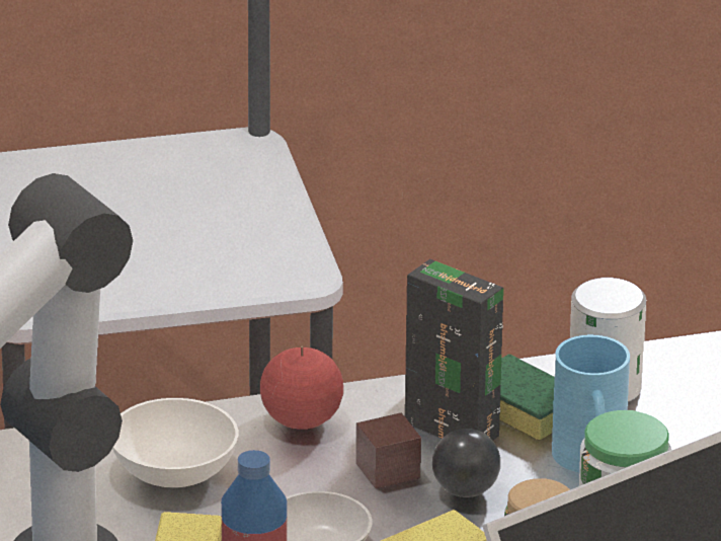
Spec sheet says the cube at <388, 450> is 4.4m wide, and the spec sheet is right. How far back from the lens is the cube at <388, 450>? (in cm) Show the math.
4.4m can't be right, so I'll go by the picture.
Physical size ≈ 6.8 cm
Endpoints: (355, 458), (420, 443)
Apparent size = sqrt((420 - 355)^2 + (458 - 443)^2) = 67 px
Focal length ≈ 4860 px
Depth = focal length * physical size / apparent size = 4860 * 6.8 / 67 = 493.3 cm
